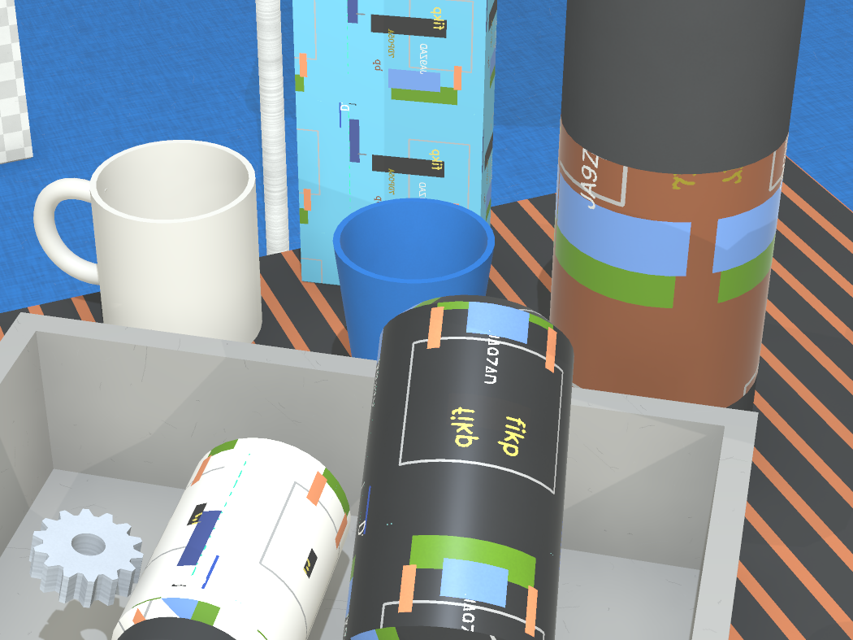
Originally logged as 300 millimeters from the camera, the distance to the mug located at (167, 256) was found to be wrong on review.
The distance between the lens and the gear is 683 millimeters.
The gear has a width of 39 millimeters.
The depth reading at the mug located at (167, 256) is 859 millimeters.
